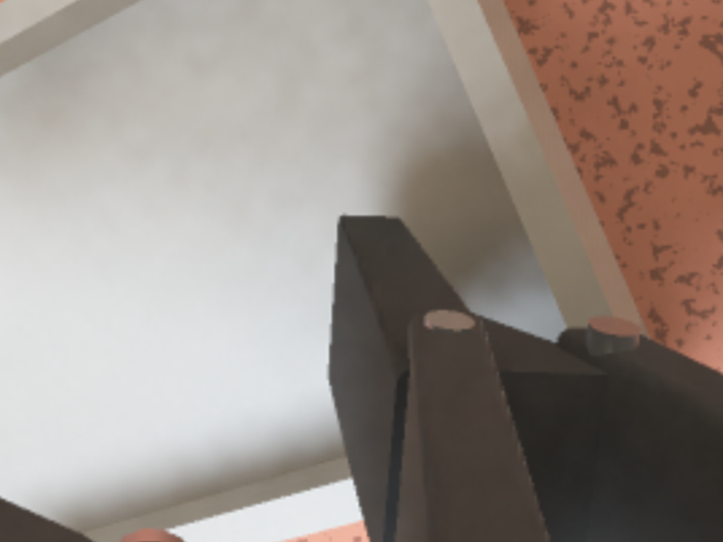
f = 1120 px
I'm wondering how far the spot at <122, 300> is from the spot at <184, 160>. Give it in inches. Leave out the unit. 1
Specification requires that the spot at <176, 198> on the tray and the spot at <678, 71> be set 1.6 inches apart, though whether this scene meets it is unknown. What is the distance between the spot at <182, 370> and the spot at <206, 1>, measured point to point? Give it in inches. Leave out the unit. 2.2
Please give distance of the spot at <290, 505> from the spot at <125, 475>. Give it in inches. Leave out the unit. 1.5
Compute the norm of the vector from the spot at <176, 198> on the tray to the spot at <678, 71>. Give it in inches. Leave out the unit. 2.8
